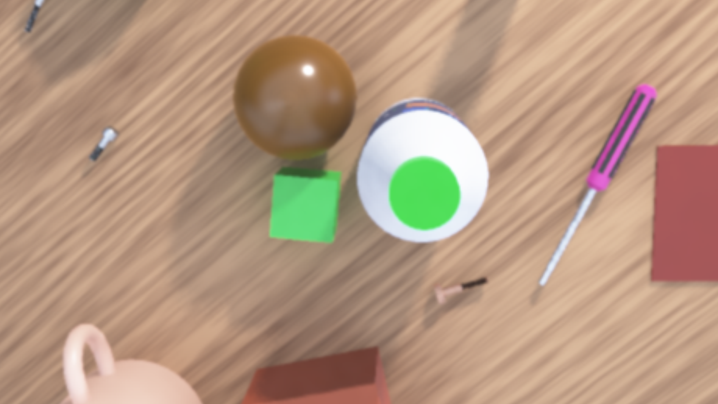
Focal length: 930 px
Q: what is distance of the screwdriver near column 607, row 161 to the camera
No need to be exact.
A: approximately 21 inches
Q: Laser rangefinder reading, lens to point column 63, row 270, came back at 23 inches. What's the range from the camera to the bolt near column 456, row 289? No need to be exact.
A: approximately 22 inches
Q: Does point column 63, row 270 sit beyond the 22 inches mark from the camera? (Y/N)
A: Y
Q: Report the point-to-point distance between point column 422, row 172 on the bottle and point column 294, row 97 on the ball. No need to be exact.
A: approximately 5 inches
